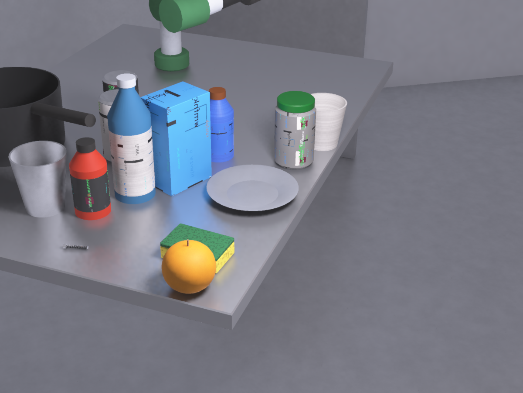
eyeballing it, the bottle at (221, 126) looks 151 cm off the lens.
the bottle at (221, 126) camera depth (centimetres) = 144
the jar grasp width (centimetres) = 7
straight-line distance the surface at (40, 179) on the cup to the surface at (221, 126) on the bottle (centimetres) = 34
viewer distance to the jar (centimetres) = 141
